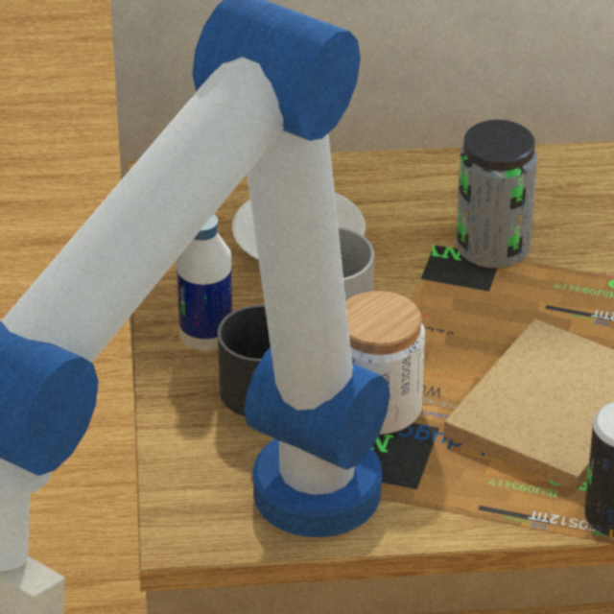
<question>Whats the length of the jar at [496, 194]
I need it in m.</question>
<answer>0.16 metres</answer>
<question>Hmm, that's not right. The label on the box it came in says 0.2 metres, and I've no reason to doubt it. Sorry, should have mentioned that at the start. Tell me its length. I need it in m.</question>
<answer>0.2 metres</answer>
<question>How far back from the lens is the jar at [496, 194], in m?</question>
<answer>3.34 metres</answer>
